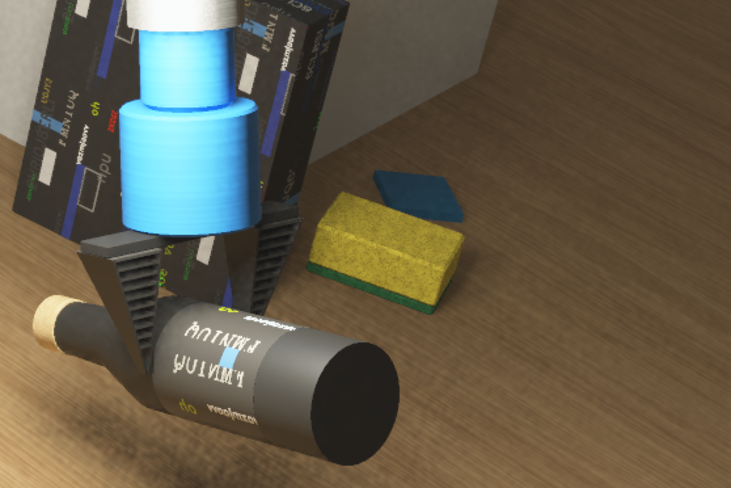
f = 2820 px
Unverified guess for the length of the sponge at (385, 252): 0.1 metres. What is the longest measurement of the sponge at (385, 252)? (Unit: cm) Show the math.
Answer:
Distance ≈ 178.0 cm
Edge pixels: (317, 228), (452, 276)
Size in the image = √((452 − 317)² + (276 − 228)²) = 143 px
Physical size = distance × size in the image ÷ focal length = 178.0 × 143 ÷ 2820 = 9.0 cm
